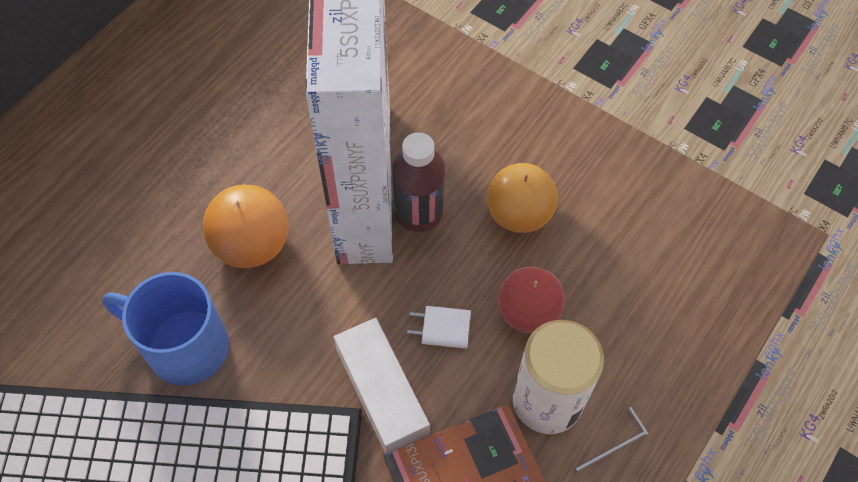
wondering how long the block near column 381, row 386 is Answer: 11.9 cm
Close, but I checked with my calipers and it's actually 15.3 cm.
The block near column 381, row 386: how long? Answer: 15.3 cm
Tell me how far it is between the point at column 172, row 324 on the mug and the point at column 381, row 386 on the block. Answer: 28.7 cm
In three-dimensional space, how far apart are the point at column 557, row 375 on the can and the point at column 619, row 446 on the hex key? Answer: 17.9 cm
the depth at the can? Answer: 95.9 cm
